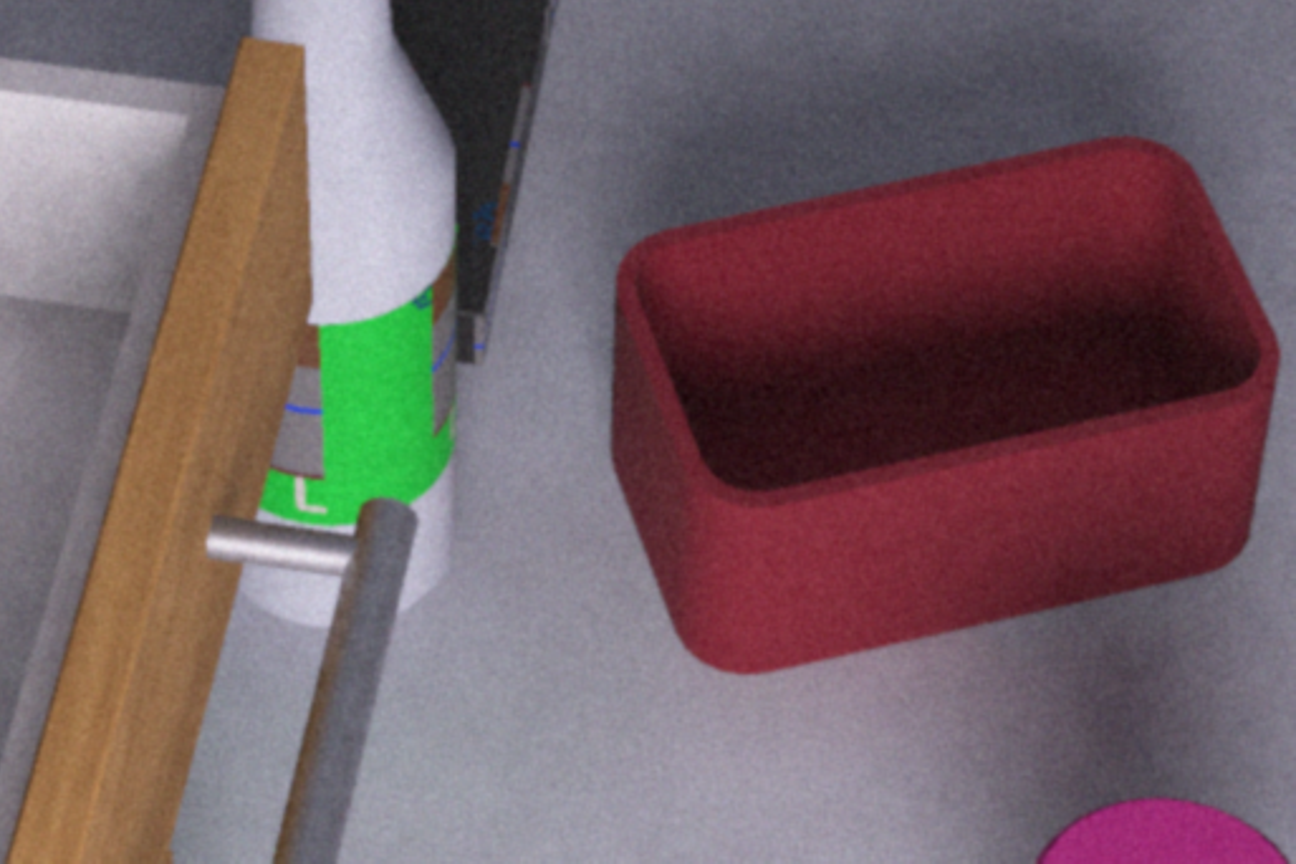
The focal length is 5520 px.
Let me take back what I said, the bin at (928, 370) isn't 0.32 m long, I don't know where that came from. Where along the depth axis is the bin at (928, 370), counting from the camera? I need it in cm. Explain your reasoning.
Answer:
True size ≈ 16.8 cm
Edge pixels: (614, 474), (1272, 327)
Size in the image = √((1272 − 614)² + (474 − 327)²) = 674 px
Distance = focal length × true size / size in the image = 5520 × 16.8 / 674 = 137.6 cm
